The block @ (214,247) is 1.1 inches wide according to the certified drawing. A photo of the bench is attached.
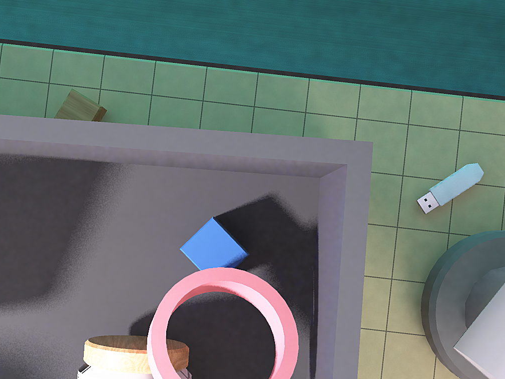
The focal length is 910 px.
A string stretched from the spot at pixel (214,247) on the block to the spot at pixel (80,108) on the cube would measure 4.7 inches.
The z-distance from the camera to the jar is 19.9 inches.
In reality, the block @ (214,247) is 1.1 inches wide.
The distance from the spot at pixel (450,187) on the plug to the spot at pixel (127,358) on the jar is 8.8 inches.
